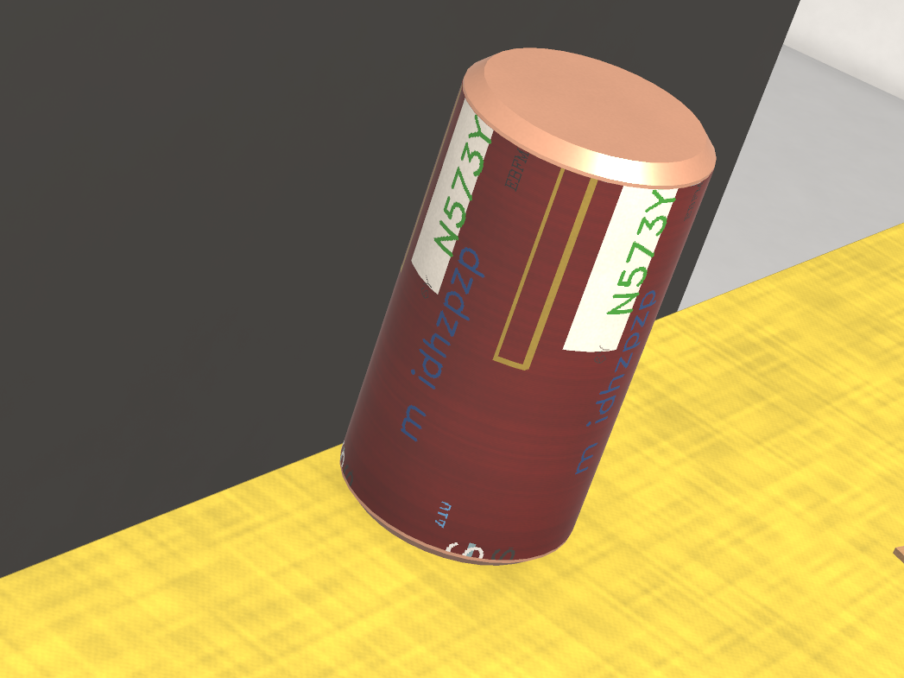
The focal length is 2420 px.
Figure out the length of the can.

Roughly 13.4 cm

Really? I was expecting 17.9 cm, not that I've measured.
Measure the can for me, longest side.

Roughly 13.4 cm

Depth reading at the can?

Roughly 58.9 cm

